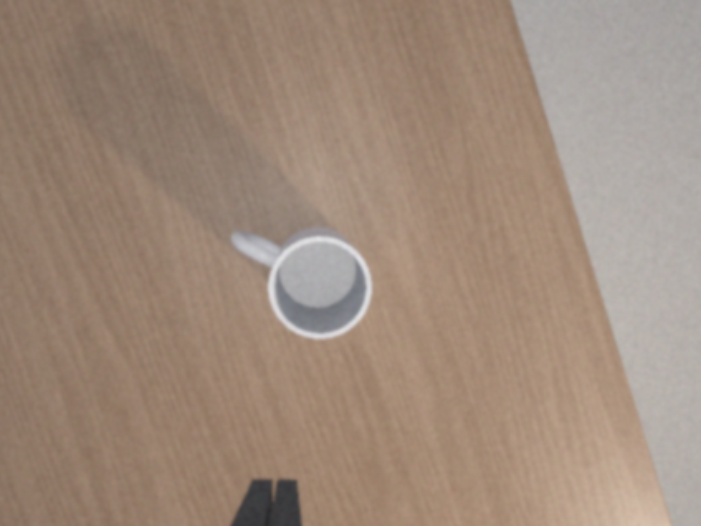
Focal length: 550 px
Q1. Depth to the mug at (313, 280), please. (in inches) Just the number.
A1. 17.8

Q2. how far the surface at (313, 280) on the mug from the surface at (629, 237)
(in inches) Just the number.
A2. 46.7

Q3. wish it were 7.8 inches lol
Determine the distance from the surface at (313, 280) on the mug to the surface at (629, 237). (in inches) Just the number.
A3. 46.7

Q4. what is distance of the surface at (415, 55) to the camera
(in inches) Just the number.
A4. 17.2

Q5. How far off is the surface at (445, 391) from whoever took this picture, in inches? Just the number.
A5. 18.9

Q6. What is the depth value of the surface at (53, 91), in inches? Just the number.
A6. 16.5

